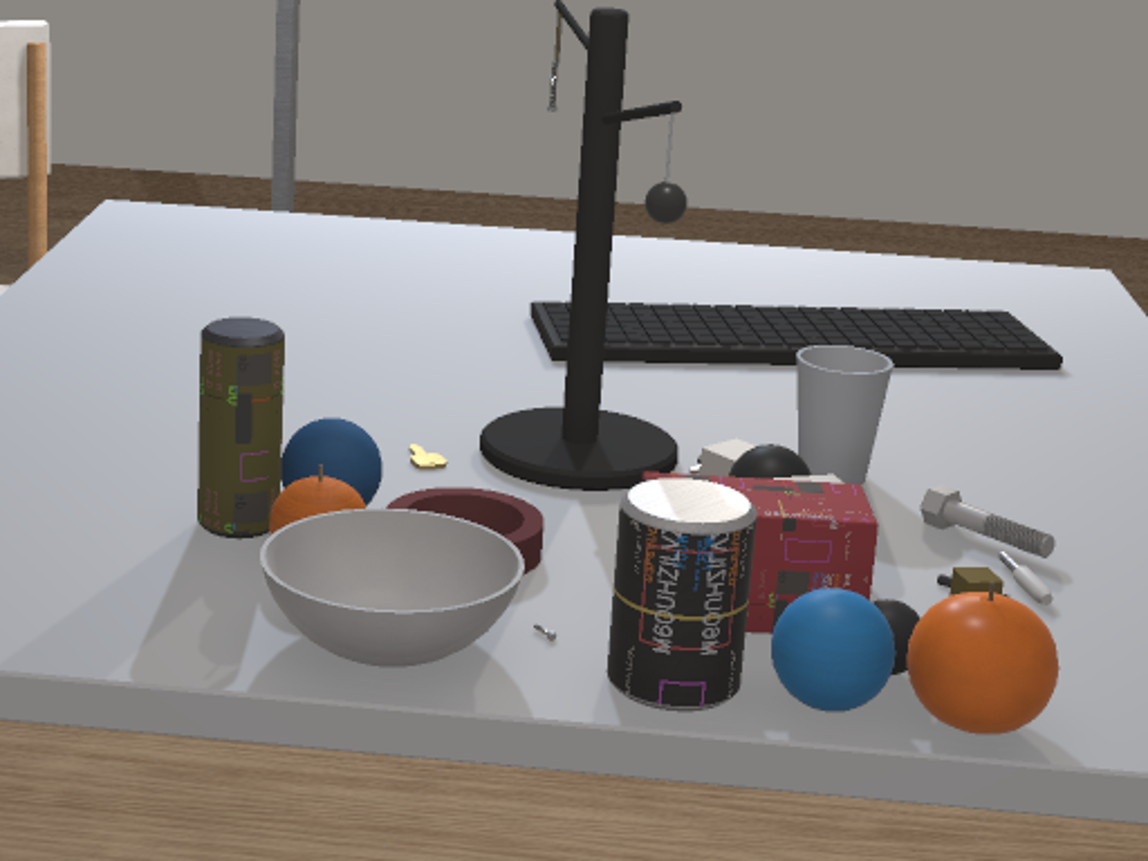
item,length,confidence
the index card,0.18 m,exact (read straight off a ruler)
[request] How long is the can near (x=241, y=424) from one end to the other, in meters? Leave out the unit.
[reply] 0.14
